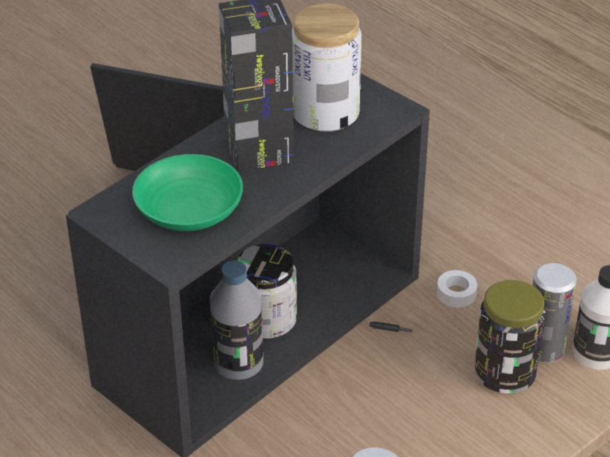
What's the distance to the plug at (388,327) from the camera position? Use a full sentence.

The distance from the camera to the plug at (388,327) is 1.89 meters.

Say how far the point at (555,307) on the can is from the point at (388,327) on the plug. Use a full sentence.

The point at (555,307) on the can and the point at (388,327) on the plug are 0.23 meters apart.

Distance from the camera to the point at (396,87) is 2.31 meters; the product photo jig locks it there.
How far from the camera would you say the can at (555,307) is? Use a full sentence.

Relative to the camera, the can at (555,307) sits at a depth of 1.78 meters.

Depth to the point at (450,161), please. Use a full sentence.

Seen from the camera, the point at (450,161) lies at a depth of 2.16 meters.

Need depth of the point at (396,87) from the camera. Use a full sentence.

The depth at the point at (396,87) is 2.31 meters.

